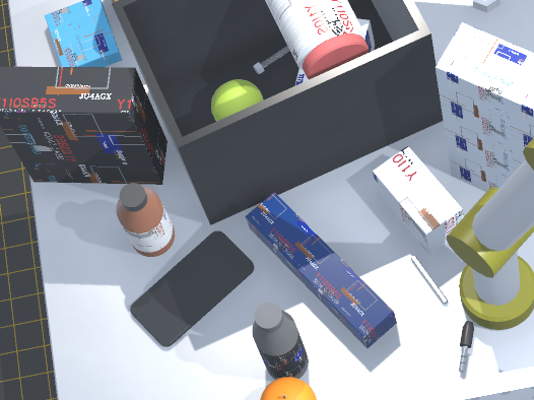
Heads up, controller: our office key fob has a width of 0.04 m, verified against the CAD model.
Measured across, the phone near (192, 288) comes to 0.07 m.
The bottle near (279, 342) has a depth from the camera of 2.23 m.
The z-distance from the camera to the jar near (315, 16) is 2.27 m.
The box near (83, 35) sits 2.55 m from the camera.
